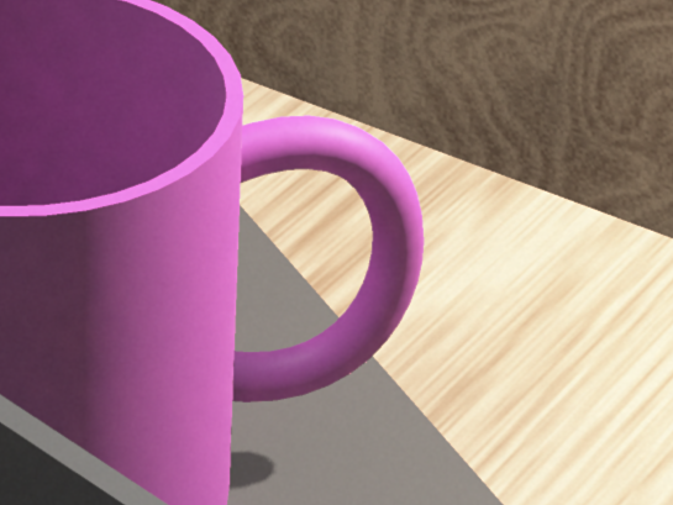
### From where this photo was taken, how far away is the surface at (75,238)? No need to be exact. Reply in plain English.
51 centimetres, roughly.

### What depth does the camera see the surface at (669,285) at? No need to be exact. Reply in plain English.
Maybe 66 centimetres.

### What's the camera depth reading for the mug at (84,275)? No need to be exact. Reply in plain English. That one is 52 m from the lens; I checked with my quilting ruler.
That 52 m doesn't fit this picture. I'd estimate 52 centimetres.

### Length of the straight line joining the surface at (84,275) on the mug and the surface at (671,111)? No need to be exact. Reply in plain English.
Close to 48 centimetres.

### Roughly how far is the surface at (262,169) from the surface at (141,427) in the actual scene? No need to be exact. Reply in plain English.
The distance is about 5 centimetres.

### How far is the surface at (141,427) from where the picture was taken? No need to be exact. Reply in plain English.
Estimated at 54 centimetres.

